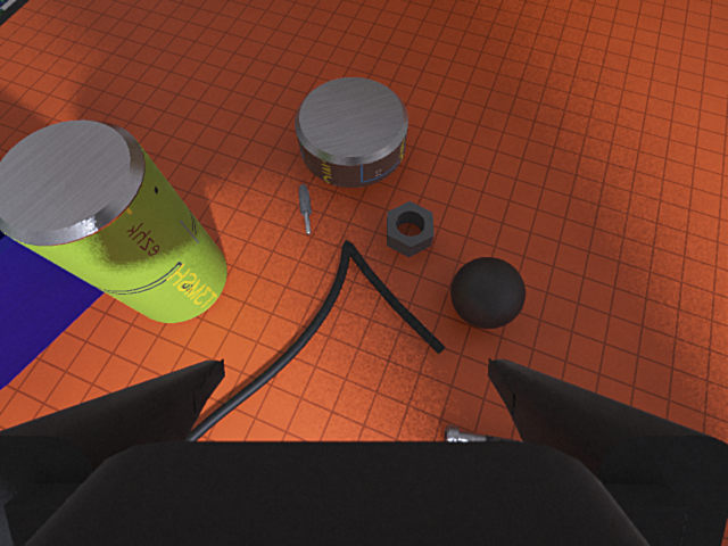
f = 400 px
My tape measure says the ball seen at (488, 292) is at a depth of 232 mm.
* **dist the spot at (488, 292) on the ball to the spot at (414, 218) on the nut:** 87 mm
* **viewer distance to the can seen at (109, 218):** 167 mm
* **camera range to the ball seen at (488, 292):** 232 mm
